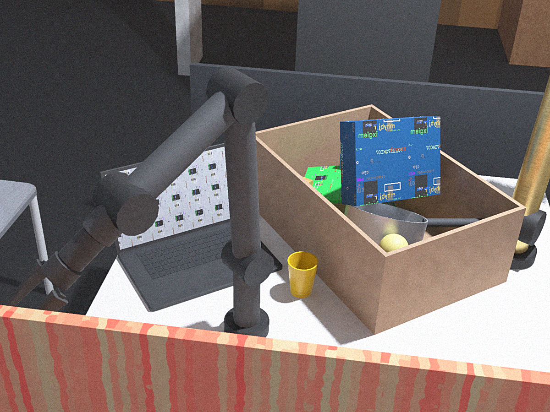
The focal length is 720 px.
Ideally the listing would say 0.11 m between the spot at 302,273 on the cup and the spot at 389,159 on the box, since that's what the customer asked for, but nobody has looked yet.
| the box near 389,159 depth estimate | 1.72 m |
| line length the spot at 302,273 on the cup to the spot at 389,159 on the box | 0.347 m |
